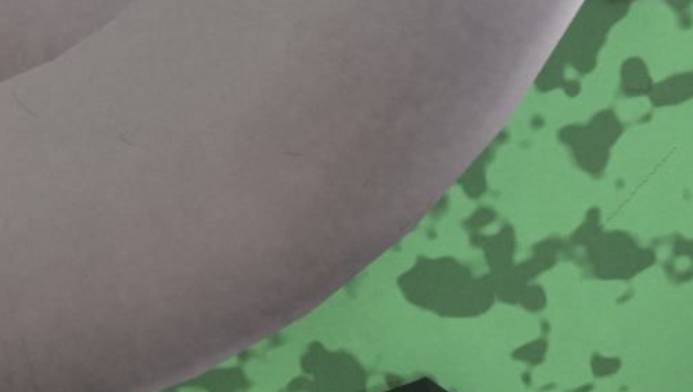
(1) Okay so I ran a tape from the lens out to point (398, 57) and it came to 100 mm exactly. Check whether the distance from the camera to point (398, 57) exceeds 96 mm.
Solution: Yes.
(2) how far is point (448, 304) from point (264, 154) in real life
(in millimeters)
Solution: 47 mm.
